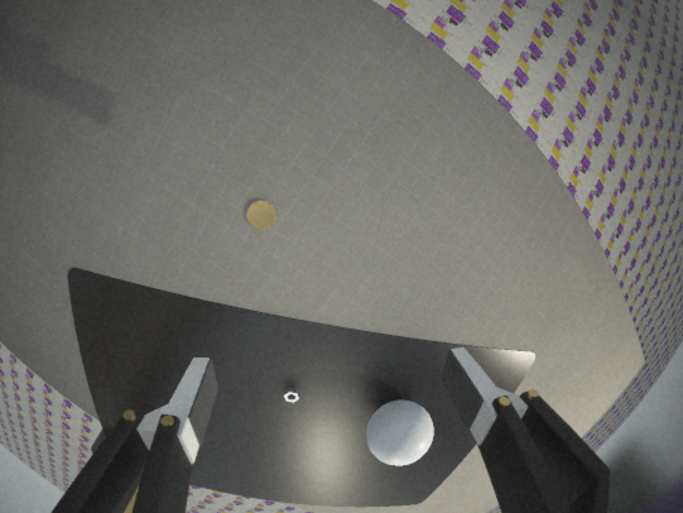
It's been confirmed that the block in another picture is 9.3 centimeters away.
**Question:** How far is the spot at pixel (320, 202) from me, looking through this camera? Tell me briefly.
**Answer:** Roughly 21.7 centimeters.

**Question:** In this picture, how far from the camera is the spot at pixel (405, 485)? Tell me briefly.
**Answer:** Looks like 35.8 centimeters.

